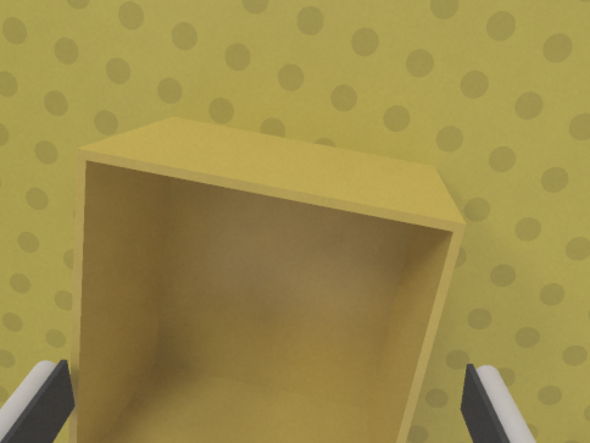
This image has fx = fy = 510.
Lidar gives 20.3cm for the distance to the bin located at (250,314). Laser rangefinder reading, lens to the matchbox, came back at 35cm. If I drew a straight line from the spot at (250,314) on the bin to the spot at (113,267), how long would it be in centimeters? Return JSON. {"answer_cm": 6.4}
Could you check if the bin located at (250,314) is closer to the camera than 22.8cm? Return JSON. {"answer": true}
